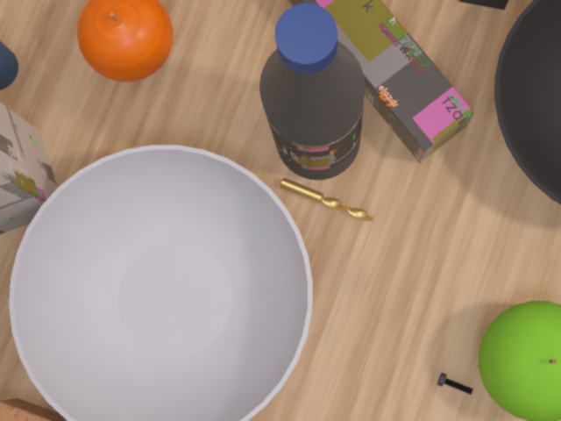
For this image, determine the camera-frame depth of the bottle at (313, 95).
Looks like 52.2 cm.
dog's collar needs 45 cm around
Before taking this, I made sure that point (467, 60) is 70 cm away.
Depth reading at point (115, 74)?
That's 67.4 cm.
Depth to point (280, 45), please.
That's 47.1 cm.
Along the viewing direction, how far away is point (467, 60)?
The answer is 70 cm.
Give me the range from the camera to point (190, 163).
Depth: 65.7 cm.
